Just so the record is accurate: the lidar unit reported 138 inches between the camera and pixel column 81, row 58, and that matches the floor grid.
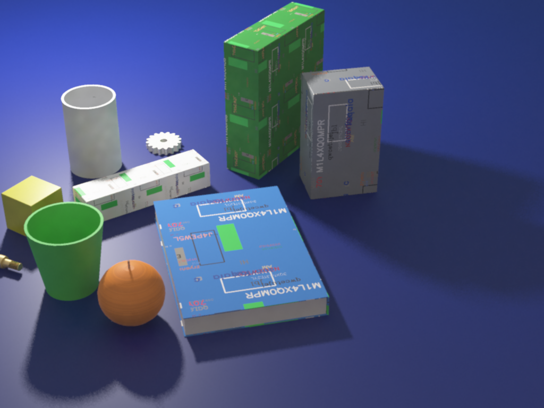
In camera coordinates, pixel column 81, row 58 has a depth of 138 inches.
